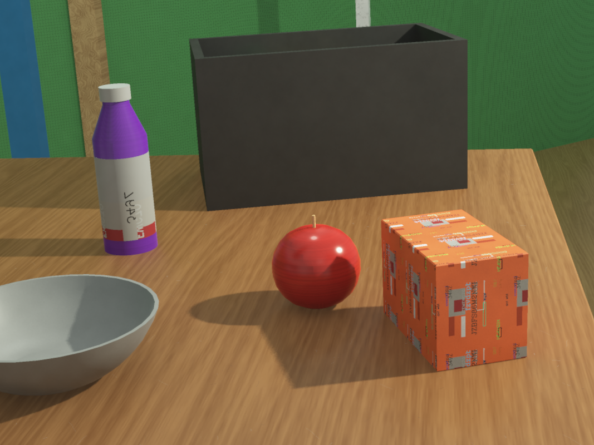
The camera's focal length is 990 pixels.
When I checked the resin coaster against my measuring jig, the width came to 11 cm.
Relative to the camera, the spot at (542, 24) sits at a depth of 479 cm.
